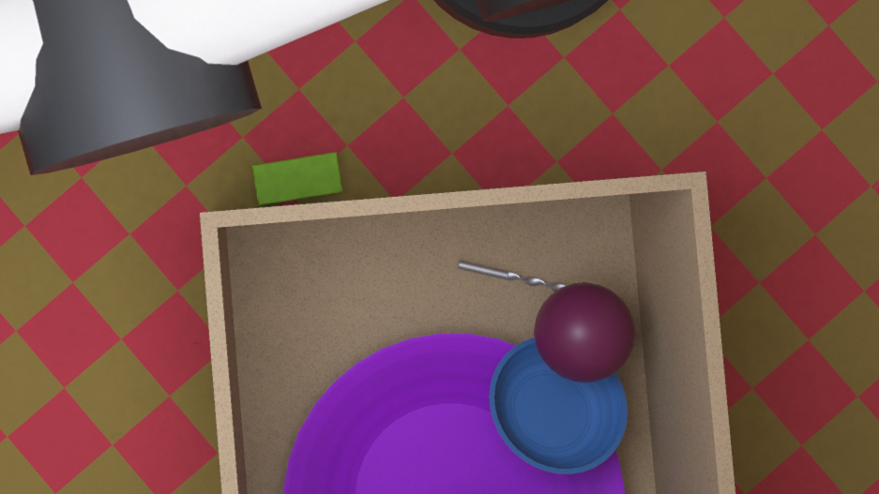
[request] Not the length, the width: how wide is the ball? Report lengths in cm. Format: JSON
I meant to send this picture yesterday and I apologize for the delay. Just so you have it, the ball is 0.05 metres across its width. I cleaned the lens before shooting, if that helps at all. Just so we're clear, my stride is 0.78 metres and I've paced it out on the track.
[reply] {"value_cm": 5}
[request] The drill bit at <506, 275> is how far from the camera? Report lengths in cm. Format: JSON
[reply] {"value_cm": 99.4}
